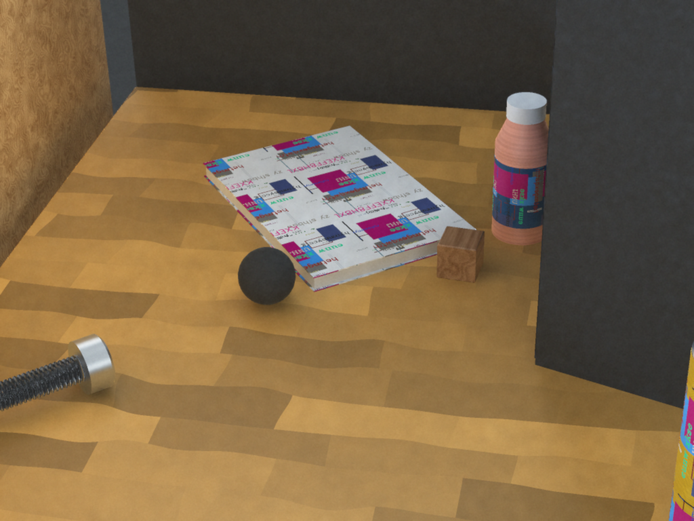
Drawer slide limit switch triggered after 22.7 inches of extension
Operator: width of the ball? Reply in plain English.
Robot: For the ball, the width is 1.6 inches.
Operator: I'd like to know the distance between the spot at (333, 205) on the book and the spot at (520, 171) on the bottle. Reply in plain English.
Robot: The segment joining the spot at (333, 205) on the book and the spot at (520, 171) on the bottle has a length of 6.3 inches.
